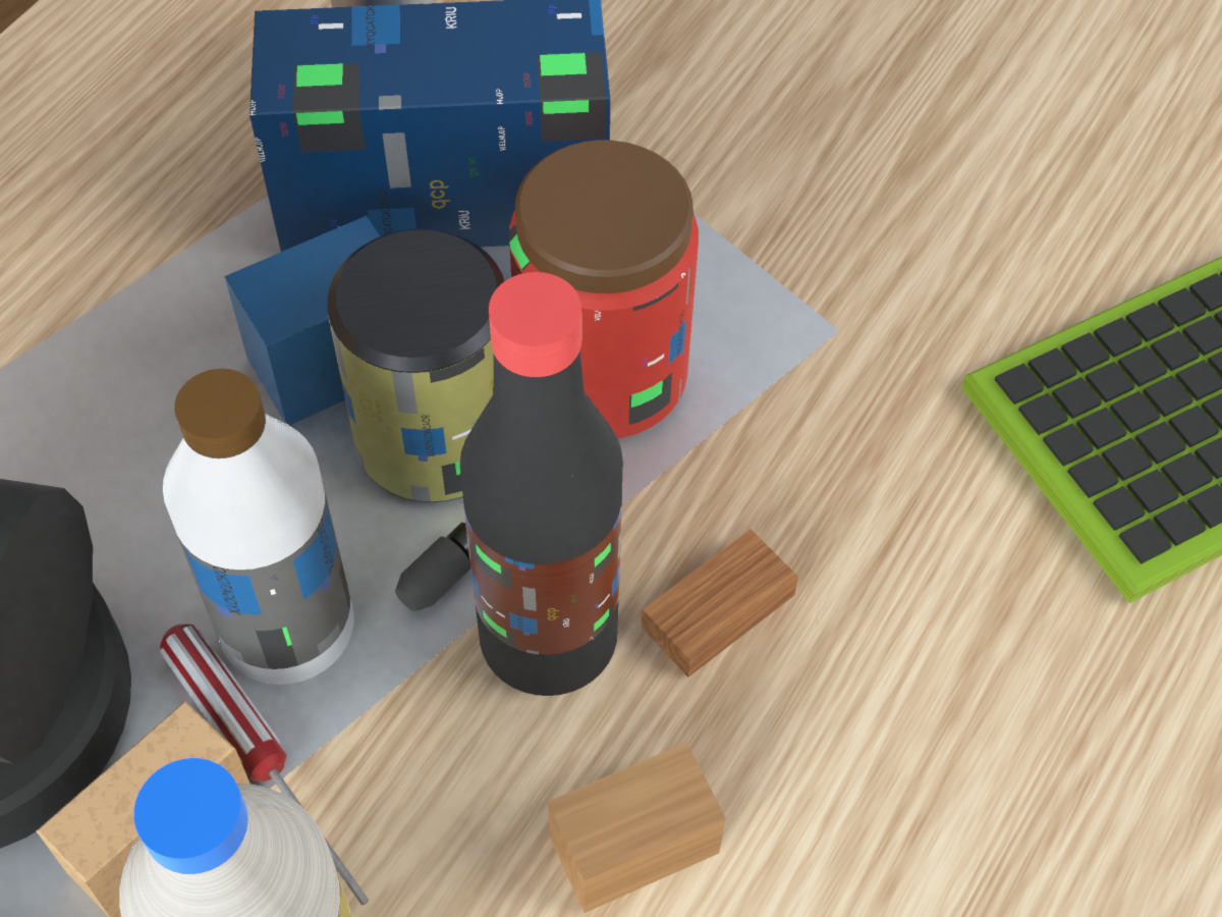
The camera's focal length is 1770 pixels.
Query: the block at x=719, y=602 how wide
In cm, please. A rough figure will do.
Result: 3
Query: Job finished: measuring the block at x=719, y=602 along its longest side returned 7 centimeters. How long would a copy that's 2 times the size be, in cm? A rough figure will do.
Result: 14
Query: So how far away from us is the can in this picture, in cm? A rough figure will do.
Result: 76
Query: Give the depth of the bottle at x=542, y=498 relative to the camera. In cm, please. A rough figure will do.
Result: 67
